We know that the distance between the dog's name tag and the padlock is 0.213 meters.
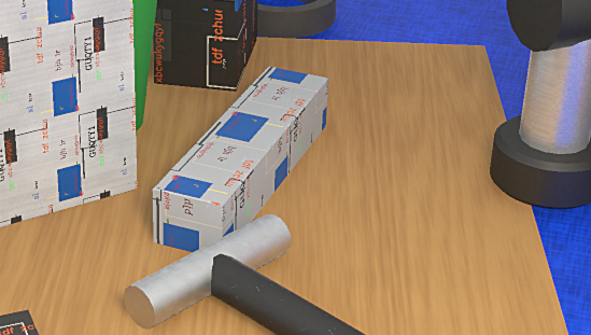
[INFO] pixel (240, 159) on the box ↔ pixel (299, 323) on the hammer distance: 0.151 meters
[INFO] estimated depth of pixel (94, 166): 0.839 meters
